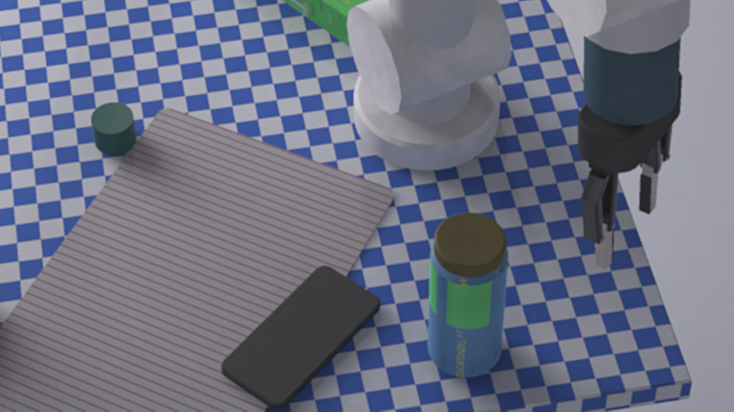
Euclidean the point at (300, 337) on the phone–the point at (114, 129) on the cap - 0.9 feet
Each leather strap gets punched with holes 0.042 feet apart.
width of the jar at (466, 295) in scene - 0.2 feet
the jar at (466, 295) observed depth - 5.2 feet
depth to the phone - 5.5 feet
